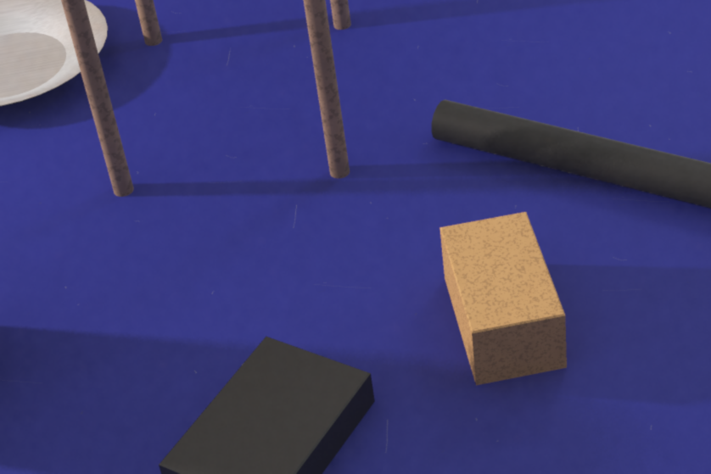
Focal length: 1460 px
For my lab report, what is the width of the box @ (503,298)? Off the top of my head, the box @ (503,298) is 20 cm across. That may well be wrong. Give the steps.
Distance from the camera: about 73.8 cm
Opposite edges: (455, 311), (553, 283)
Apparent size = sqrt((553 - 455)^2 + (311 - 283)^2) = 102 px
Actual size = distance from the camera * apparent size / focal length = 73.8 * 102 / 1460 = 5.2 cm
